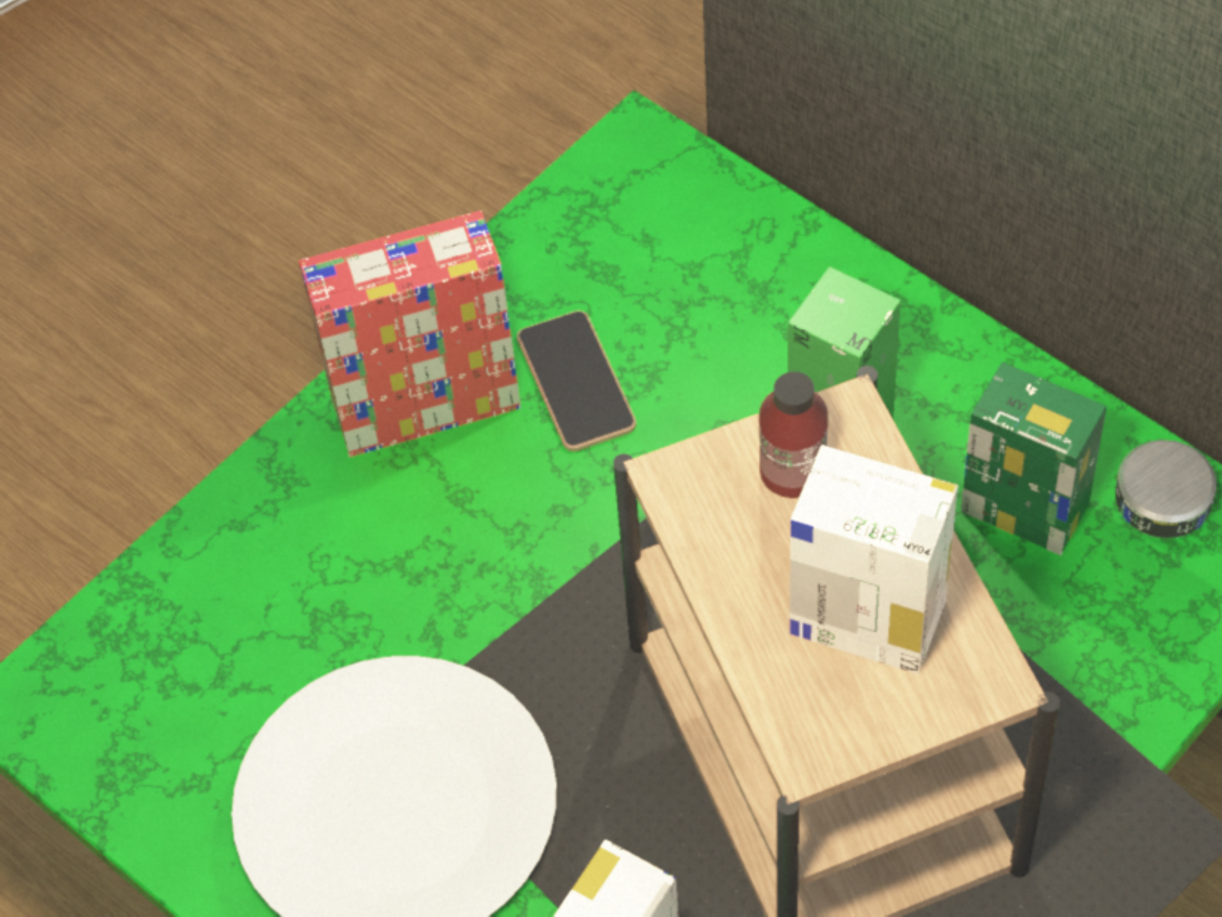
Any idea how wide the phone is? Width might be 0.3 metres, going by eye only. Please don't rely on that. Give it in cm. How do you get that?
Distance ≈ 247.7 cm
Edges: (541, 395), (610, 365)
Apparent size = √((610 - 541)² + (395 - 365)²) = 75 px
Focal length ≈ 2730 px
Real size = distance · apparent size / focal length = 247.7 · 75 / 2730 = 6.8 cm
